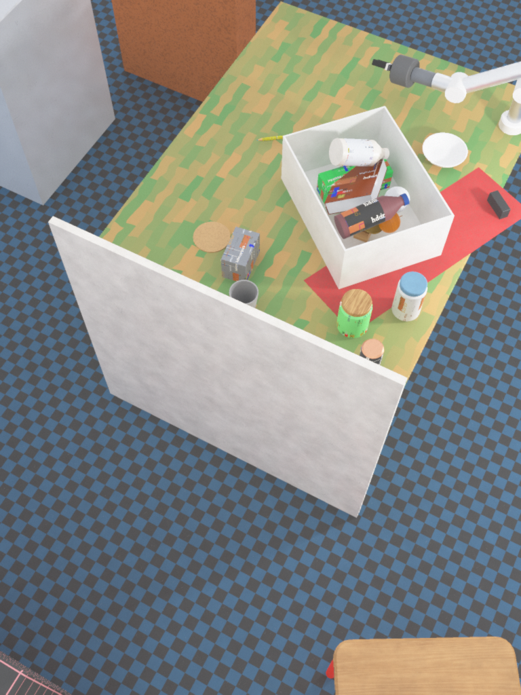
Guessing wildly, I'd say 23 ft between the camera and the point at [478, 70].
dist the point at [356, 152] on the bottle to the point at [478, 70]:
6 ft
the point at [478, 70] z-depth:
12 ft
